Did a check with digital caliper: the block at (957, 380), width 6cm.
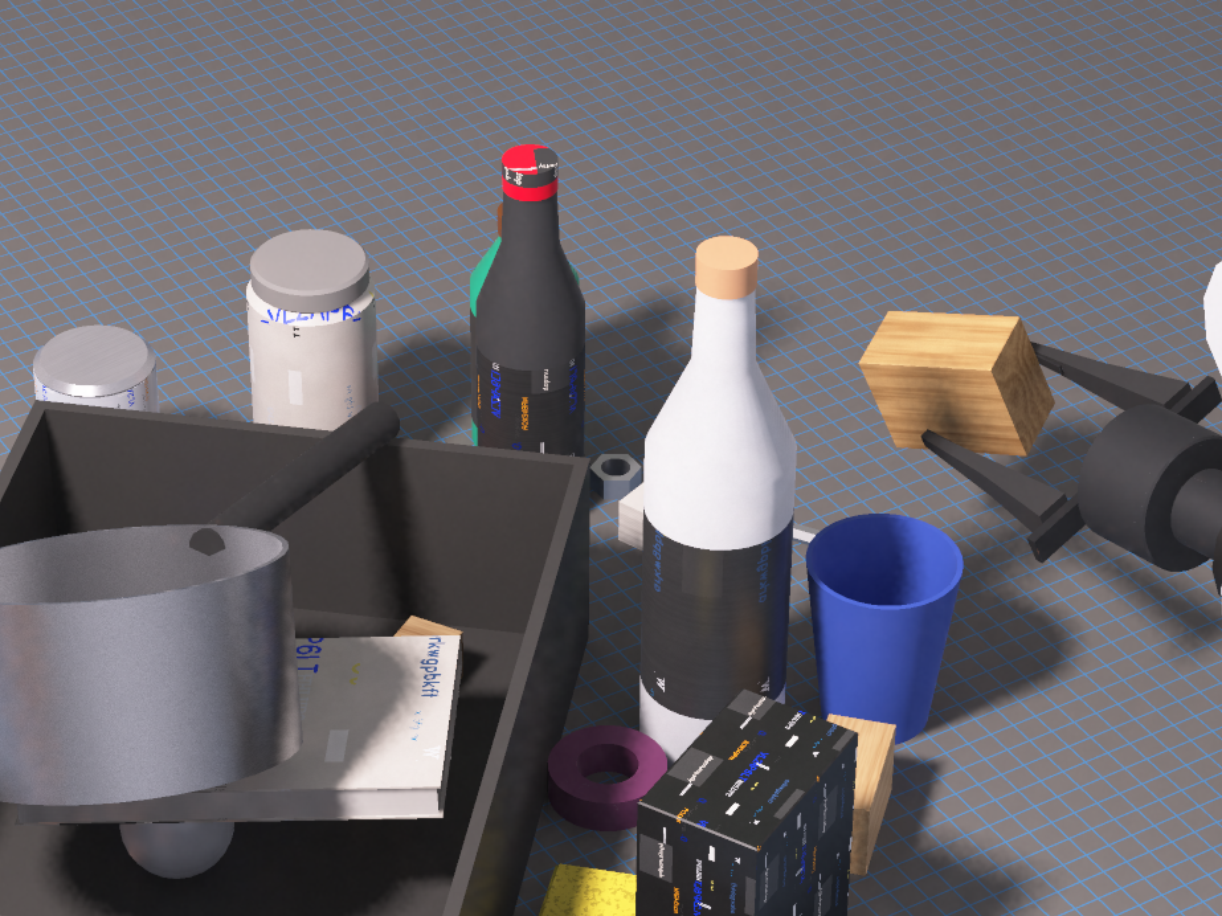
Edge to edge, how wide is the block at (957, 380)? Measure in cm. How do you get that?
Real span = 6.0 cm (your figure)
No estimate is needed, so the answer is 6.0 cm.
